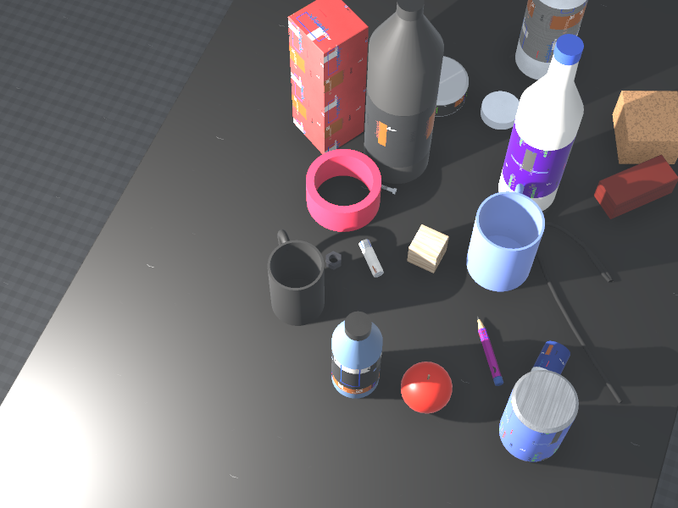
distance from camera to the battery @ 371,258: 141 centimetres
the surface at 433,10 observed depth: 162 centimetres
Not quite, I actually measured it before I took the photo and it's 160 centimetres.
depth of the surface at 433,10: 160 centimetres
